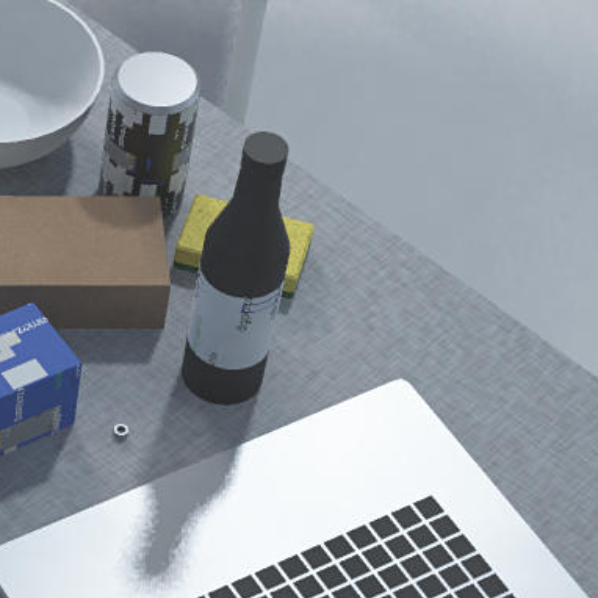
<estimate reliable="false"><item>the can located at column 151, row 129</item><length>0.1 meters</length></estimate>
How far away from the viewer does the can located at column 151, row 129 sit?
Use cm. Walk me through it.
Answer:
Real size ≈ 10.8 cm
Edge pixels: (138, 196), (161, 54)
Apparent size = √((161 − 138)² + (196 − 54)²) = 144 px
Focal length ≈ 2610 px
Depth = focal length × real size ÷ apparent size = 2610 × 10.8 ÷ 144 = 195.8 cm
